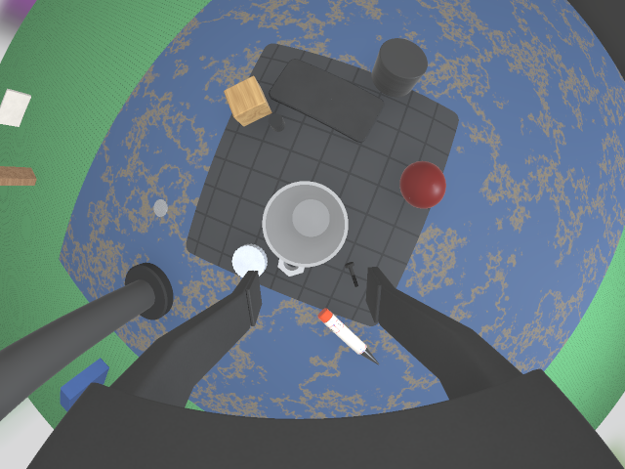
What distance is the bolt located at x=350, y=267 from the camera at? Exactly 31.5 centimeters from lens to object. Relative to the camera, the bolt located at x=350, y=267 sits at a depth of 31.5 centimeters.
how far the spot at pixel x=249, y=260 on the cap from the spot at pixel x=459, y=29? Between the spot at pixel x=249, y=260 on the cap and the spot at pixel x=459, y=29, the distance is 48.2 centimeters.
